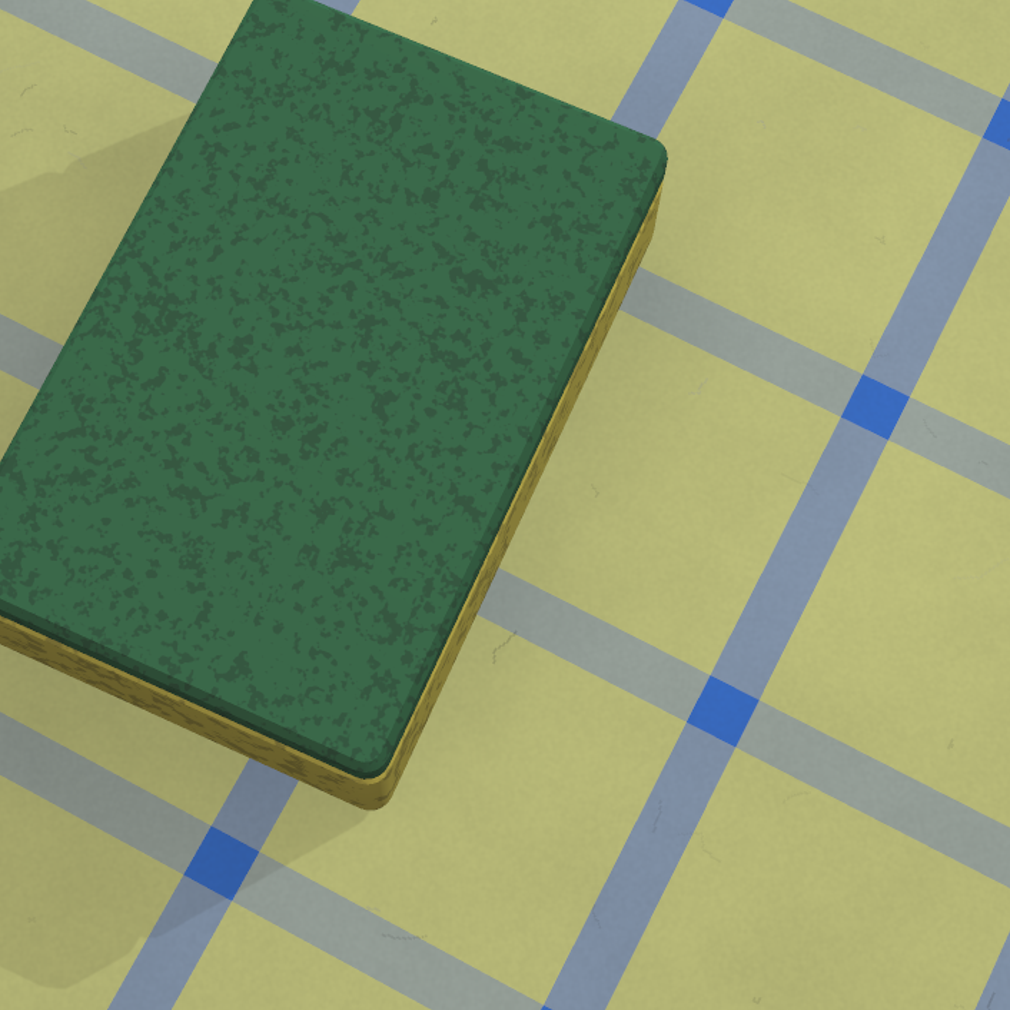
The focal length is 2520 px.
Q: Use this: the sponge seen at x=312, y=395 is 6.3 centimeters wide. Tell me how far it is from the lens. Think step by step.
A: Actual size ≈ 6.3 cm (as stated)
Edge pixels: (97, 284), (534, 487)
Apparent size = sqrt((534 - 97)^2 + (487 - 284)^2) = 482 px
Depth = focal length * actual size / apparent size = 2520 * 6.3 / 482 = 32.9 cm
